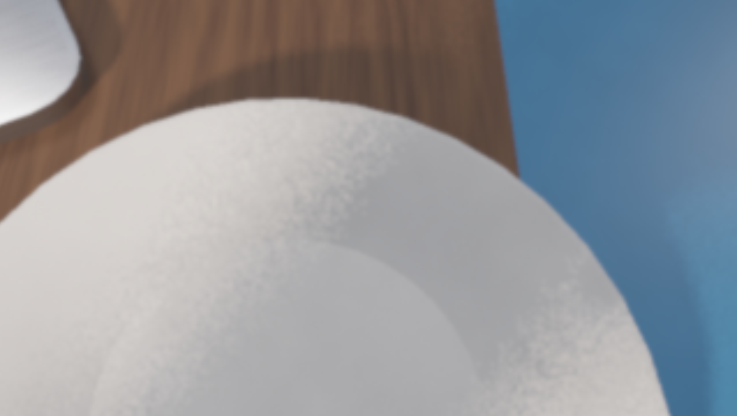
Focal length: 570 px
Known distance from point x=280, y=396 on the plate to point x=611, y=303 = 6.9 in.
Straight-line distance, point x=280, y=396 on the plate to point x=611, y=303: 6.9 in.
